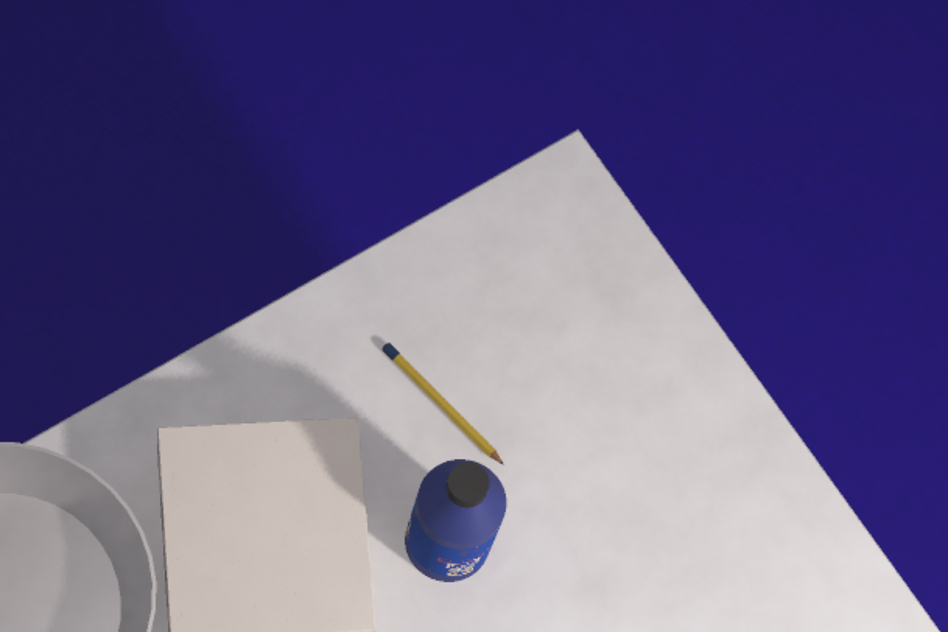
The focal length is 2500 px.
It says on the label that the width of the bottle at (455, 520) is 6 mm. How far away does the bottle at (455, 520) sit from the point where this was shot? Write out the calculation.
6 mm can't be right, so I'll go by the picture.
Real span ≈ 6.4 cm
Edge pixels: (414, 504), (495, 536)
Span in the image = √((495 - 414)² + (536 - 504)²) = 87 px
Depth = focal length · real span / span in the image = 2500 · 6.4 / 87 = 183.9 cm
